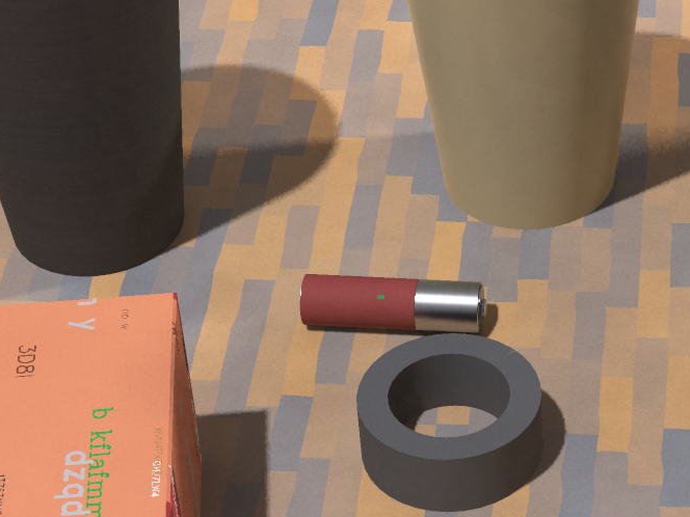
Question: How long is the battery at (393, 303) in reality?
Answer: 2 inches

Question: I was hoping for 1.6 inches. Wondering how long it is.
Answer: 2 inches

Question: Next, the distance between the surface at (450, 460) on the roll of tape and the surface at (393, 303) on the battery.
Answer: 2.8 inches

